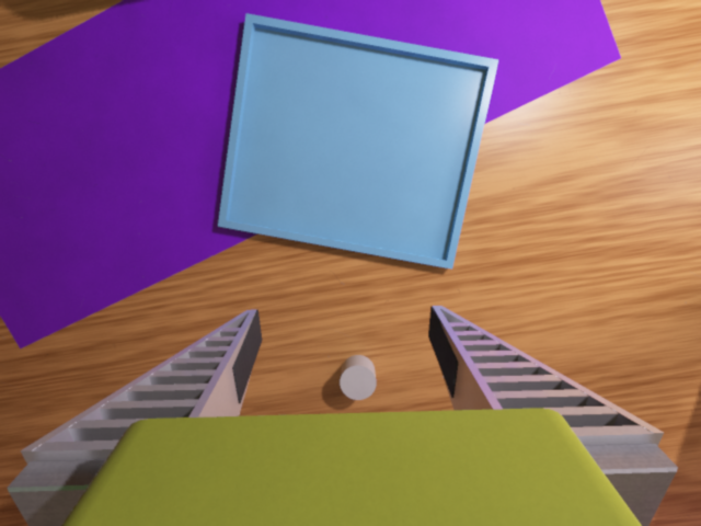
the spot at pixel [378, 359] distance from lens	33.8 cm
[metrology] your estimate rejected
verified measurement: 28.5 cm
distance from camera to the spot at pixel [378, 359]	28.5 cm
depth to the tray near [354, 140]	26.1 cm
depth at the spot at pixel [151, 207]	27.3 cm
